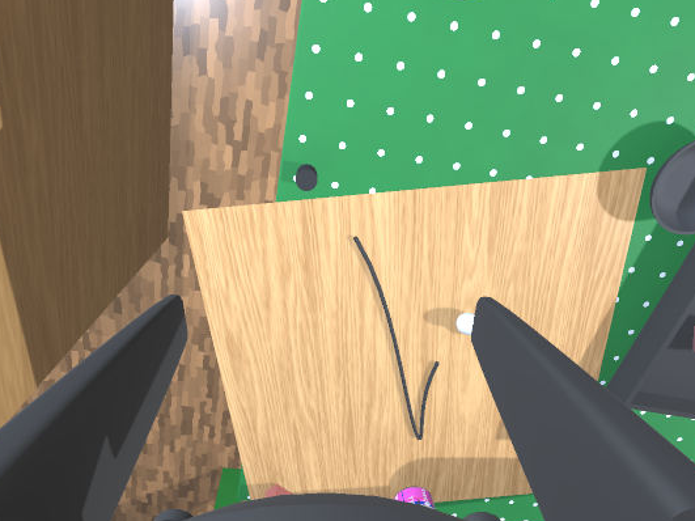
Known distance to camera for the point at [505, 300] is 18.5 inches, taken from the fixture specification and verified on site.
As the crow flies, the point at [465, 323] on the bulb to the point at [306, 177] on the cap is 8.8 inches.
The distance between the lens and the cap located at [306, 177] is 14.8 inches.
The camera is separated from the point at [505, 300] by 18.5 inches.
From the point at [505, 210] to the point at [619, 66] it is 5.8 inches.
